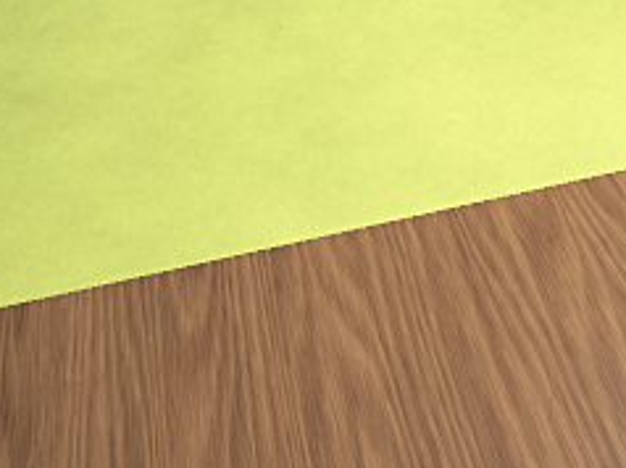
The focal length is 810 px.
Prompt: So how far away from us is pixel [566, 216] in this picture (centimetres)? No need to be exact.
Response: 25 centimeters.

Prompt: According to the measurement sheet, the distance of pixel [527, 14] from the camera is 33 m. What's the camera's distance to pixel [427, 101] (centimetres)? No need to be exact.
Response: 30 centimeters.

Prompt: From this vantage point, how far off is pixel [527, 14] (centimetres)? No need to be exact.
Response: I think there's been a mix-up: it looks like 33 centimeters, not 33 m.

